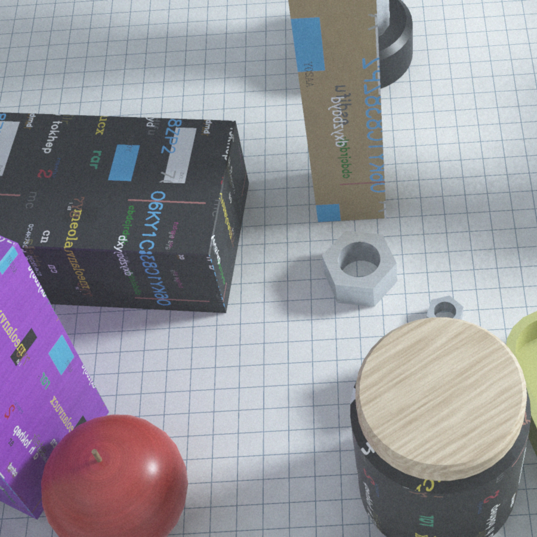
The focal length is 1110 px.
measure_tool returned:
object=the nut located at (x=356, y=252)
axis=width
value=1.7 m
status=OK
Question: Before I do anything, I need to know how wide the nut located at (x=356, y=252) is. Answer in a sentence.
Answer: I think there's been a mix-up: it looks like 1.7 inches, not 1.7 m.

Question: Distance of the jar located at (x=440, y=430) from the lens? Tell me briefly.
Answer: Approximately 19.3 inches.

